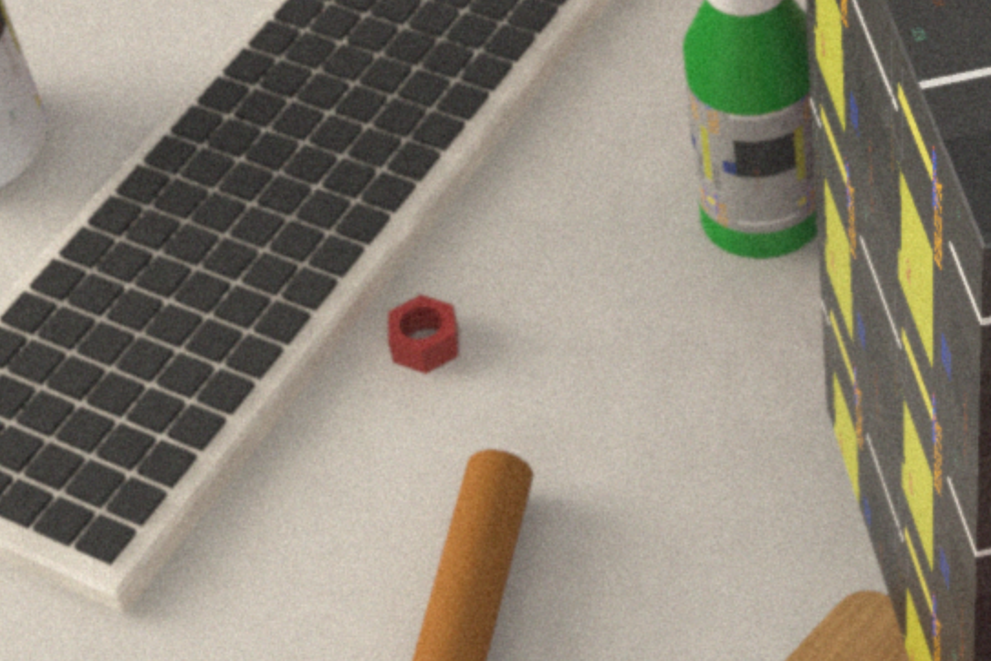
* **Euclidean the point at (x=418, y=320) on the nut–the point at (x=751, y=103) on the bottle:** 15.7 cm.
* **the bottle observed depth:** 92.1 cm.
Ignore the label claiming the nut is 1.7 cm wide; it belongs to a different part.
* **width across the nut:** 2.7 cm.
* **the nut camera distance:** 97.2 cm.
